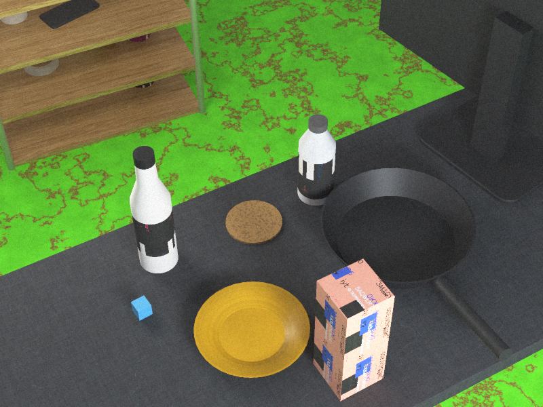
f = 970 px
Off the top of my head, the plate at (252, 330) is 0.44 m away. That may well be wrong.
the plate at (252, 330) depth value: 1.42 m
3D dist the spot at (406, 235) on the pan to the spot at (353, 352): 0.33 m
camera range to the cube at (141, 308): 1.43 m
